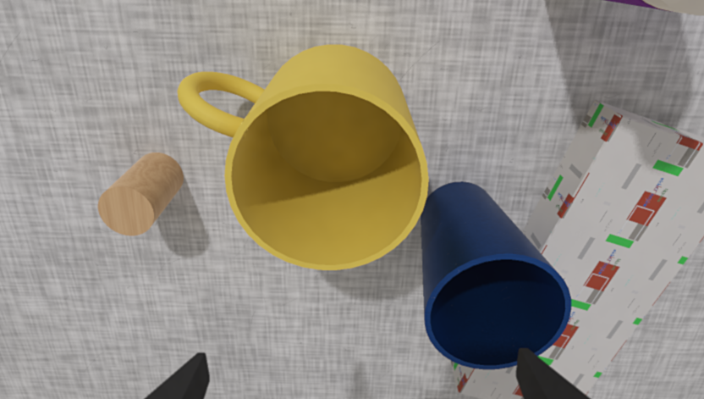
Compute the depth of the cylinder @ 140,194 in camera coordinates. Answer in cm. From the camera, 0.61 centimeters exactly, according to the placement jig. I think there's been a mix-up: it looks like 27.5 centimeters, not 0.61 centimeters.
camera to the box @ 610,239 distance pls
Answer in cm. 31 centimeters
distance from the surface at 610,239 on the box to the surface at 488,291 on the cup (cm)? 8.5 centimeters
